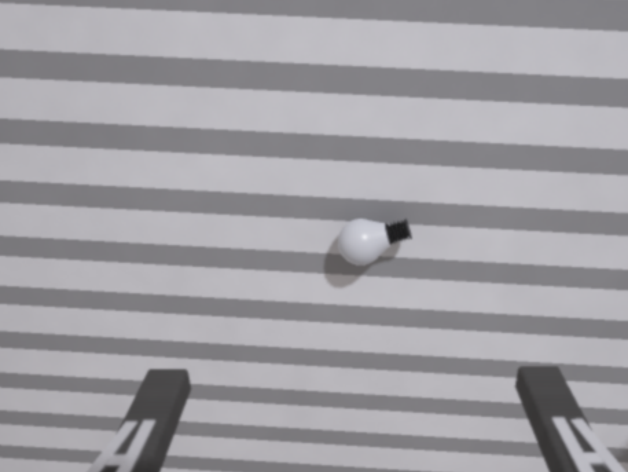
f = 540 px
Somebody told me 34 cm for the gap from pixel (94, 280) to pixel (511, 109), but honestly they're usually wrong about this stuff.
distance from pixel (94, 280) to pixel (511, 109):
25 cm
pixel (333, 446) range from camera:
37 cm
